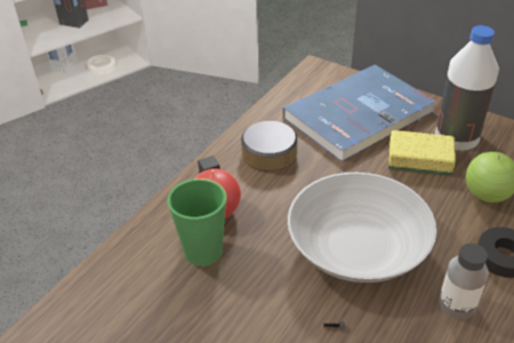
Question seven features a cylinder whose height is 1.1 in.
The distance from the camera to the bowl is 33.7 in.
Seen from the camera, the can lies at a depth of 36.6 in.
